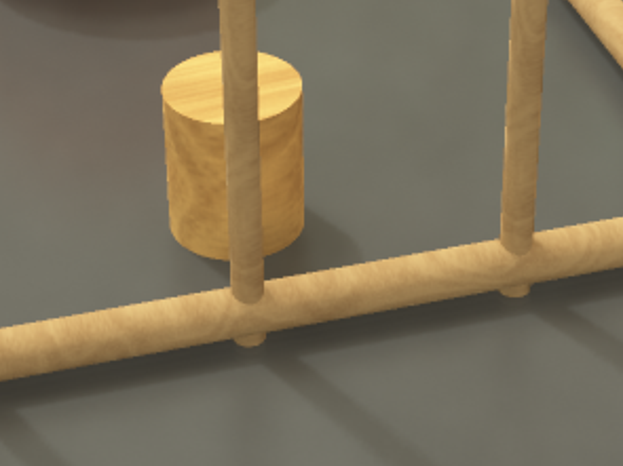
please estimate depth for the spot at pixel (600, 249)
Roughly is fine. 40 centimeters.
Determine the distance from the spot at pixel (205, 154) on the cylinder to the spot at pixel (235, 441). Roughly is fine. 6 centimeters.
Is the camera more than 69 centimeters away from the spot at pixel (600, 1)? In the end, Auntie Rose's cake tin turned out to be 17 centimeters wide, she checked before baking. No.
